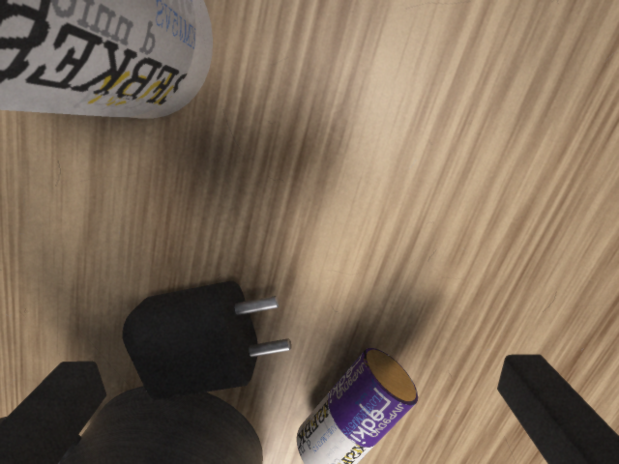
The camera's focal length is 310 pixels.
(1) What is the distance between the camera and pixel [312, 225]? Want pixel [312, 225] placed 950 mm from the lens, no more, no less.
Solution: 119 mm.
